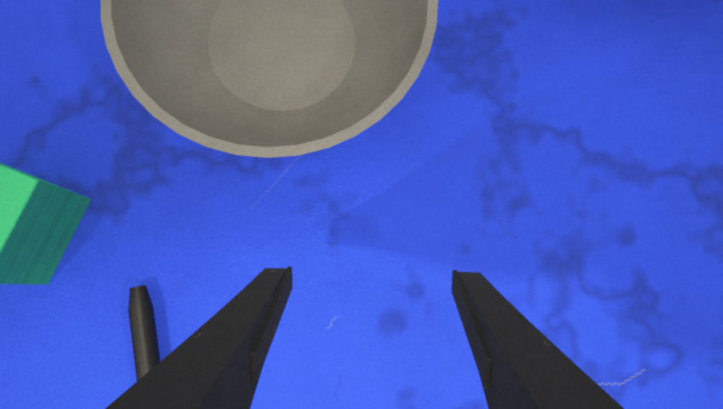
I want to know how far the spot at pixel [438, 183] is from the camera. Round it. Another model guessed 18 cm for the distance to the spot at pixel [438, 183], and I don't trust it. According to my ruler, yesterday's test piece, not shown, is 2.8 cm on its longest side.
It's about 17 cm away.
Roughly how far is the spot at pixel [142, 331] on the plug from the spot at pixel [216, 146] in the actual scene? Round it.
Roughly 6 cm in a straight line.
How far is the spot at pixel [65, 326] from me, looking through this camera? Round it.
Depth: 15 cm.
